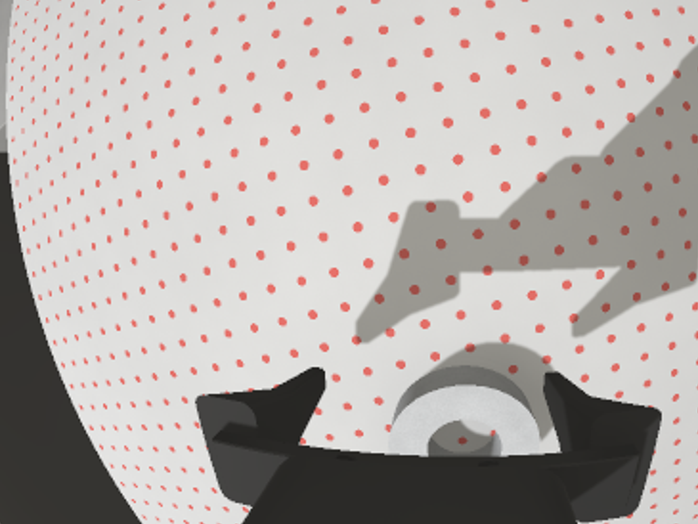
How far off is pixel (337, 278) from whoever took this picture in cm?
Approximately 17.6 centimeters.
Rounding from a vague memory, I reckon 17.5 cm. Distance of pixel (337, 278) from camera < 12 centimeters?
no
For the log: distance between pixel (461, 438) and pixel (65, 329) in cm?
About 25 centimeters.
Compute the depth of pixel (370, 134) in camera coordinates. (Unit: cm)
Approximately 16.2 centimeters.
